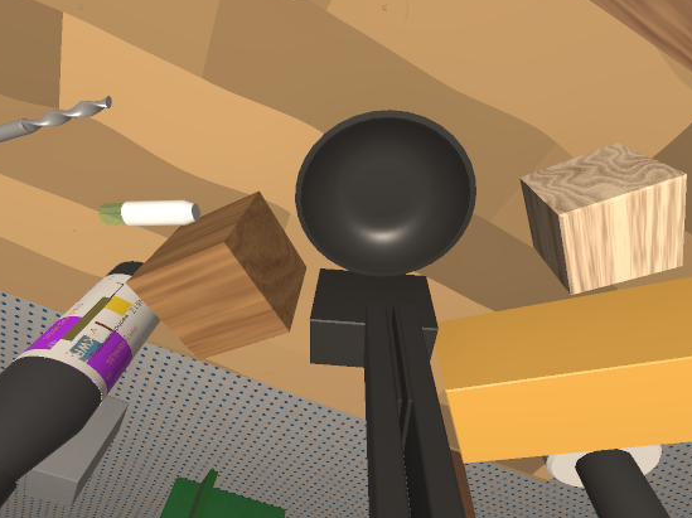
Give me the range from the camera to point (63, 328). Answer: 18.6cm.
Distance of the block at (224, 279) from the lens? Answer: 16.6cm.
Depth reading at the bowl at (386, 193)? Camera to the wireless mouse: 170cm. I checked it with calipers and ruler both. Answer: 19.6cm.
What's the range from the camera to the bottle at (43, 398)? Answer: 15.9cm.
